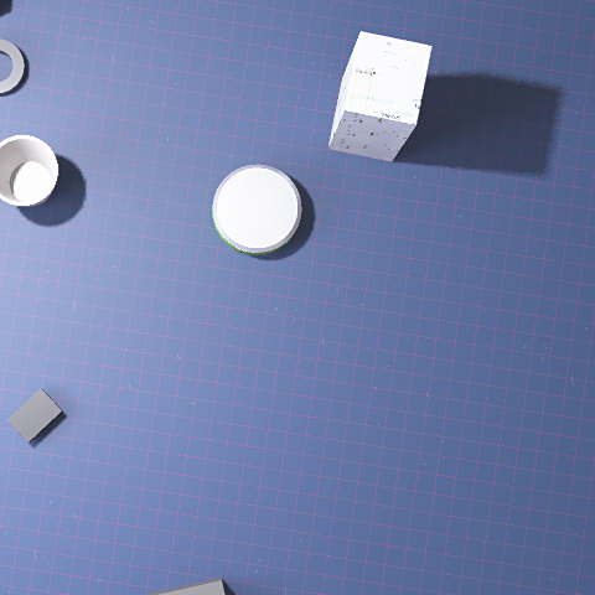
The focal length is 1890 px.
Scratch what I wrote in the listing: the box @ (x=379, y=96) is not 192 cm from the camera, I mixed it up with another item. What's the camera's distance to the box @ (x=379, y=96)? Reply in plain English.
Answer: It's roughly 163 cm from the lens.
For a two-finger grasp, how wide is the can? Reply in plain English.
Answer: Around 8 cm across.
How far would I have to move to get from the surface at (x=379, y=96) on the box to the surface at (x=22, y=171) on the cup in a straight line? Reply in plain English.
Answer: Somewhere around 39 cm.
